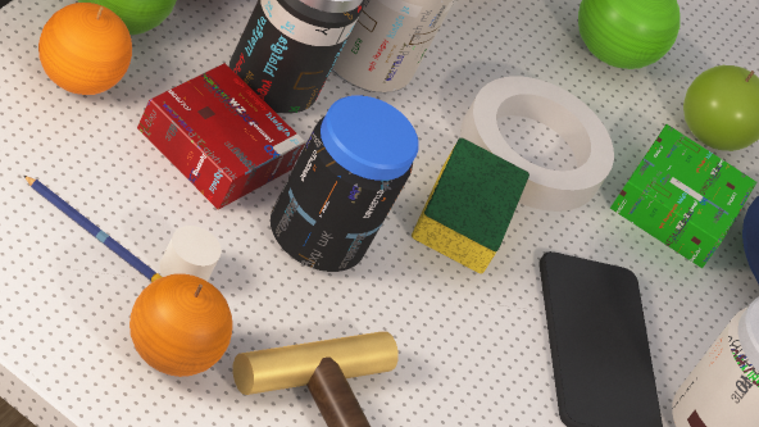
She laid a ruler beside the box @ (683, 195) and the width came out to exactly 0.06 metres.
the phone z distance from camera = 1.23 metres
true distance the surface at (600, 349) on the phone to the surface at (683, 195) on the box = 0.13 metres
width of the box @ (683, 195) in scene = 0.06 metres
